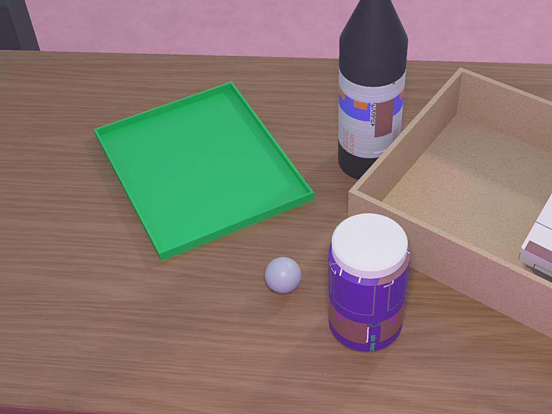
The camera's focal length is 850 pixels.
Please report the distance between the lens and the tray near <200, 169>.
107.9 cm
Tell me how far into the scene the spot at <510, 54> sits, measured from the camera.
239.5 cm
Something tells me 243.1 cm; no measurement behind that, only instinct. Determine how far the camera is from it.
239.5 cm
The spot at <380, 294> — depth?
81.3 cm
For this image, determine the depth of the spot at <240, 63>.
122.6 cm
